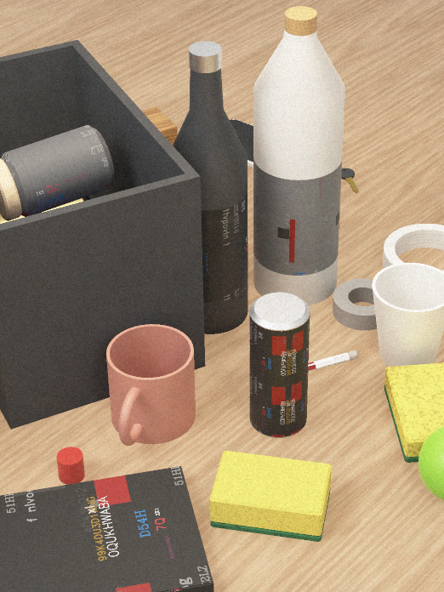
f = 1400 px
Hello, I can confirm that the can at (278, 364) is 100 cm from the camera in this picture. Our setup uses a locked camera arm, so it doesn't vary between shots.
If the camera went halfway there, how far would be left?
That comes to 50 cm.
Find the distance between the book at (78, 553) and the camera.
The camera sees the book at (78, 553) at a depth of 94 cm.
